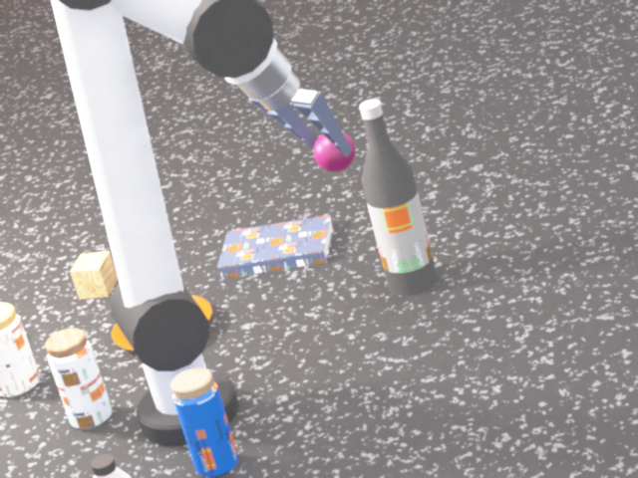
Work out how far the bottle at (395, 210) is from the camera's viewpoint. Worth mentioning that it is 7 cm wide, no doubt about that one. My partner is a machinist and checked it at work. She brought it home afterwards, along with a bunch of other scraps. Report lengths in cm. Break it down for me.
Real span = 7.0 cm (given)
Endpoints: (367, 203), (416, 191)
Apparent span = sqrt((416 - 367)^2 + (203 - 191)^2) = 50 px
Focal length: about 1940 px
Depth = focal length * real span / apparent span = 1940 * 7.0 / 50 = 271.6 cm
